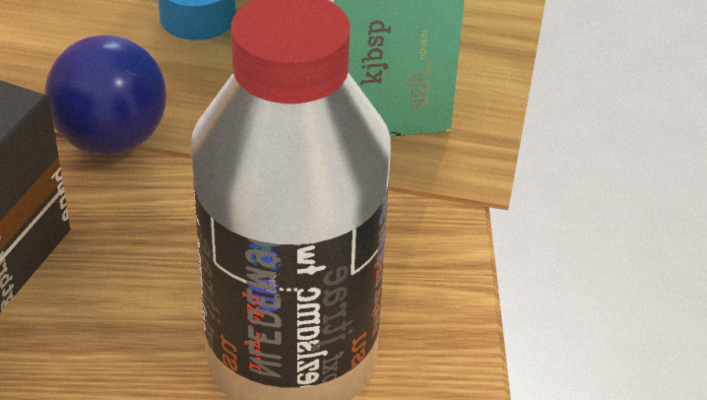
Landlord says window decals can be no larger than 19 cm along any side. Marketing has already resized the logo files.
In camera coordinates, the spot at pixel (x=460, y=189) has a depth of 48 cm.
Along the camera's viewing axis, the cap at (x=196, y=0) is 53 cm out.
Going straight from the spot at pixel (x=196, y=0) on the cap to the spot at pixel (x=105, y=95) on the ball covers 9 cm.
